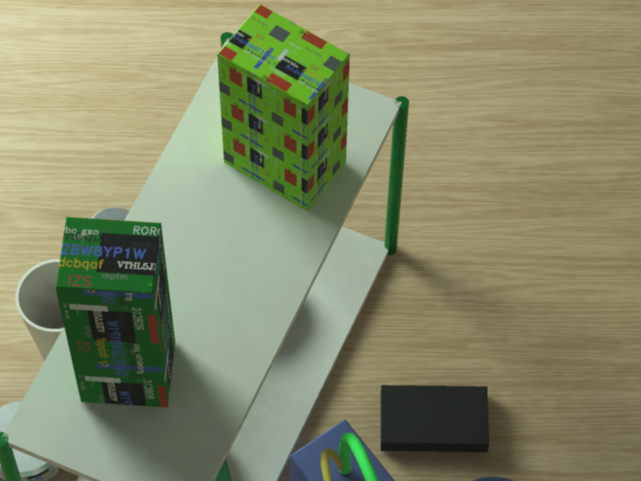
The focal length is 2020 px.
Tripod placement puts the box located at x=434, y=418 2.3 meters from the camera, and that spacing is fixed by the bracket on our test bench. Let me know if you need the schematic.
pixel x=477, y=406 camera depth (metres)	2.31
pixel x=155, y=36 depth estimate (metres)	2.59
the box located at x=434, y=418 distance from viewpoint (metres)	2.3
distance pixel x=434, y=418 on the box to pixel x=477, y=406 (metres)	0.05
